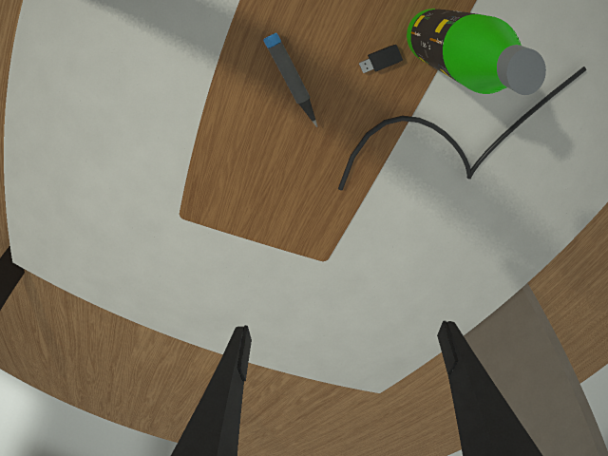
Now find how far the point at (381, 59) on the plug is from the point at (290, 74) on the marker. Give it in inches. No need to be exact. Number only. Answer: 4
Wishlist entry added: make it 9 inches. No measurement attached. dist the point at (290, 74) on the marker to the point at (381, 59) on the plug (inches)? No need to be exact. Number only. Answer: 4
